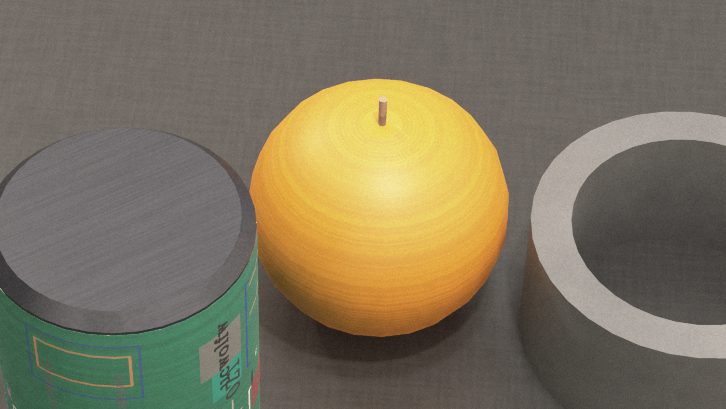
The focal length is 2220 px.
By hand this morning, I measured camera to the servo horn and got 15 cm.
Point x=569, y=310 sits 66 cm from the camera.
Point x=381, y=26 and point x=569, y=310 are 18 cm apart.
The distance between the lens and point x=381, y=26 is 81 cm.
